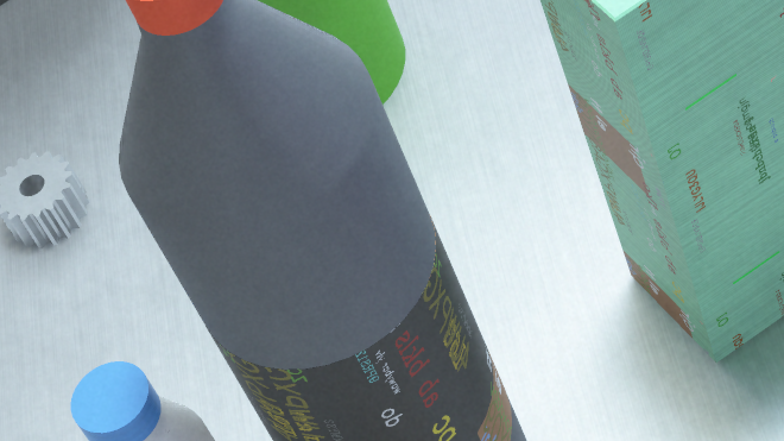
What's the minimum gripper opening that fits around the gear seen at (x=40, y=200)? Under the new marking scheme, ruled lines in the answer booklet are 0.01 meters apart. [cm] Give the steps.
Depth ≈ 100.7 cm
Opposite edges: (5, 222), (77, 177)
Size in the image = √((77 − 5)² + (222 − 177)²) = 85 px
Focal length ≈ 2140 px
True size = depth × size in the image / focal length = 100.7 × 85 / 2140 = 4.0 cm
